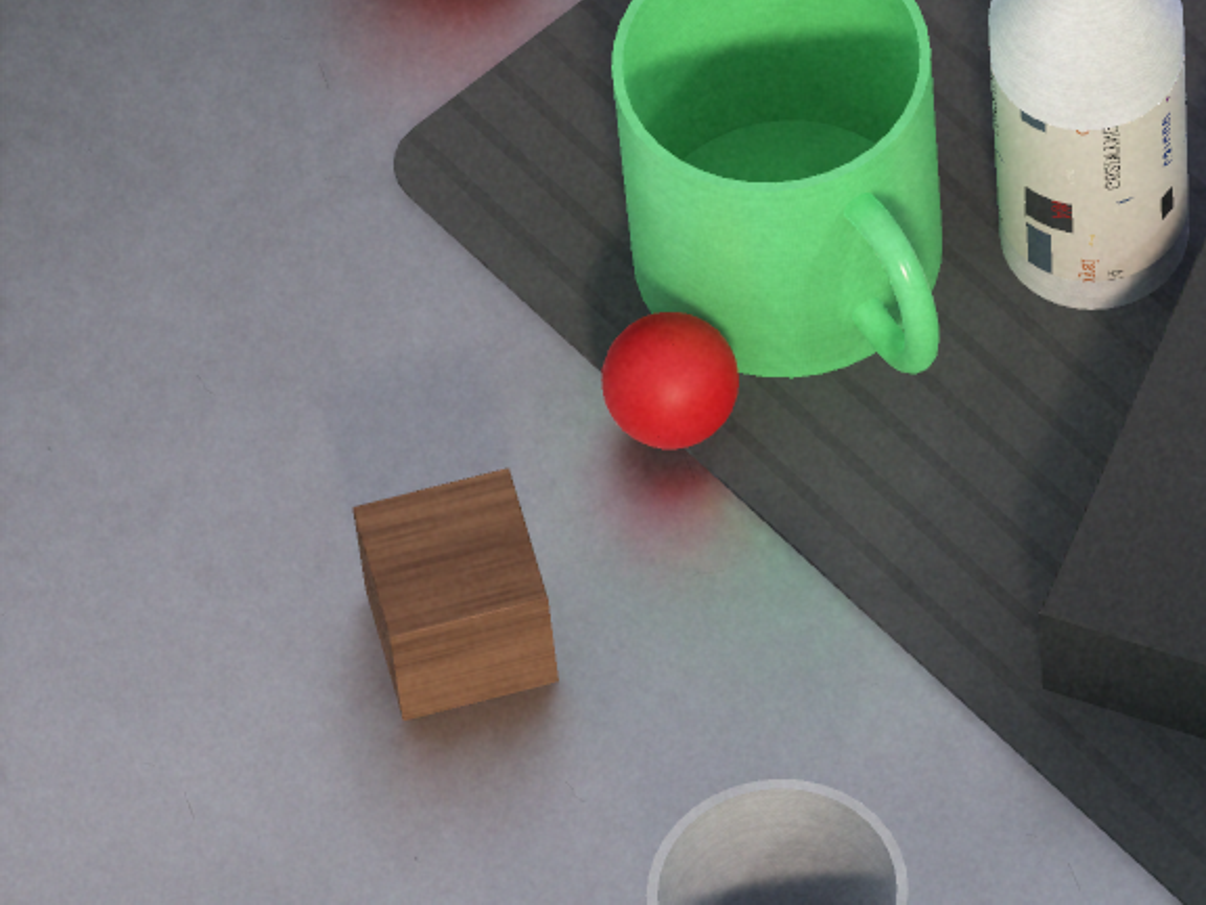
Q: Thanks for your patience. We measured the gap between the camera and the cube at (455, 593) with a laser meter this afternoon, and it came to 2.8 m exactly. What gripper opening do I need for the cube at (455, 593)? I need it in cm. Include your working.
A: Depth ≈ 280.0 cm (given)
Opposite edges: (374, 614), (538, 573)
Size in pixels = sqrt((538 - 374)^2 + (614 - 573)^2) = 169 px
Focal length ≈ 9820 px
Physical size = depth * size in pixels / focal length = 280.0 * 169 / 9820 = 4.8 cm
